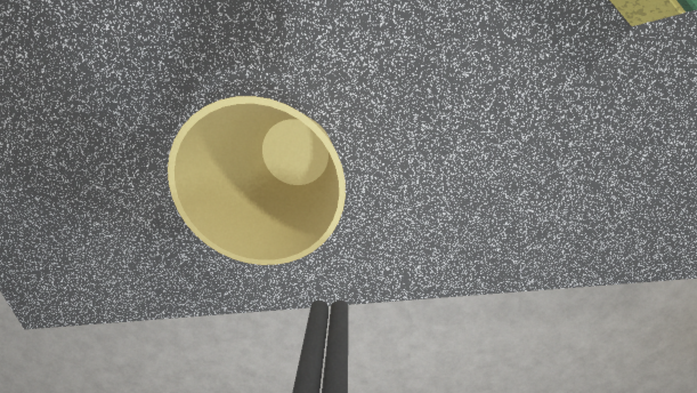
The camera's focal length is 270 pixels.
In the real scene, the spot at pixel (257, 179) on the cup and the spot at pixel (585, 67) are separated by 26 cm, point to point.
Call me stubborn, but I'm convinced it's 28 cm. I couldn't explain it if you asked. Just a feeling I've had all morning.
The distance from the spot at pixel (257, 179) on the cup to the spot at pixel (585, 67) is 26 cm.
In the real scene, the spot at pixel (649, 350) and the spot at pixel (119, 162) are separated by 203 cm, point to point.
